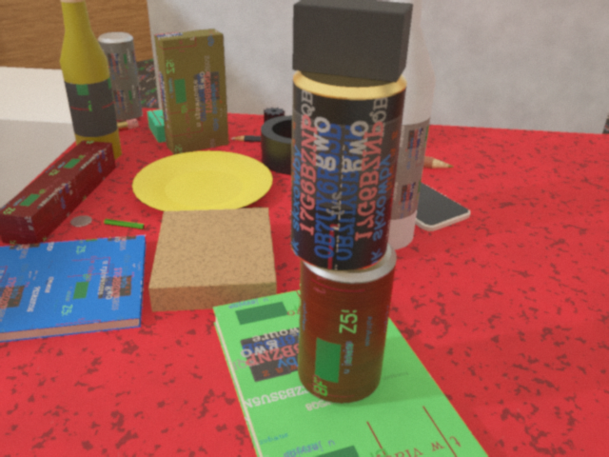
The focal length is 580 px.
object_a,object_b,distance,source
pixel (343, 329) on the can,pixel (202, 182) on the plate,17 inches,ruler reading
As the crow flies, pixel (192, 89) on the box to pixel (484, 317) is 19.9 inches.
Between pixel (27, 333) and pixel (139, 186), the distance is 10.6 inches.
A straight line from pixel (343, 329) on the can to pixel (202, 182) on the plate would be 17 inches long.
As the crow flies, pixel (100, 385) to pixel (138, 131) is 21.2 inches.
